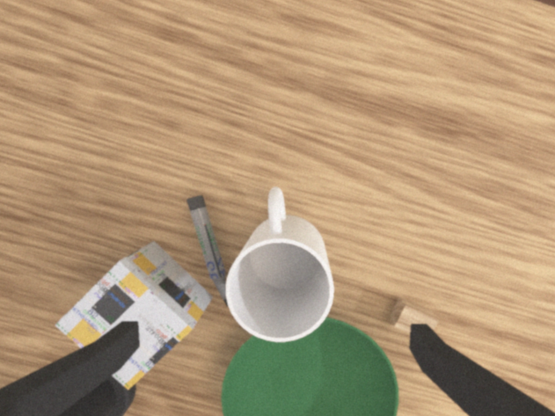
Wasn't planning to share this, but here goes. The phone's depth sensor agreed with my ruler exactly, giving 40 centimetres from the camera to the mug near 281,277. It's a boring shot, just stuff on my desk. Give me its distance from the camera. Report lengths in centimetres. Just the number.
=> 40
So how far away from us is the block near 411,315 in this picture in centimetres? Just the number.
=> 37.5
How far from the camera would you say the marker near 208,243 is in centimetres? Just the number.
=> 38.6
